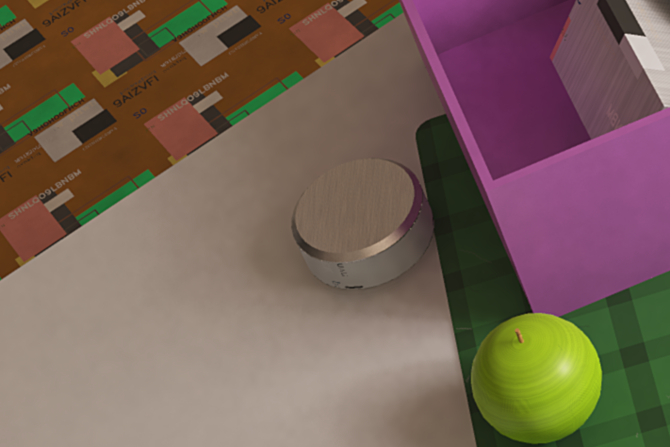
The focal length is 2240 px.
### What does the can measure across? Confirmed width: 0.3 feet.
0.3 feet

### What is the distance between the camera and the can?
That's 4.9 feet.

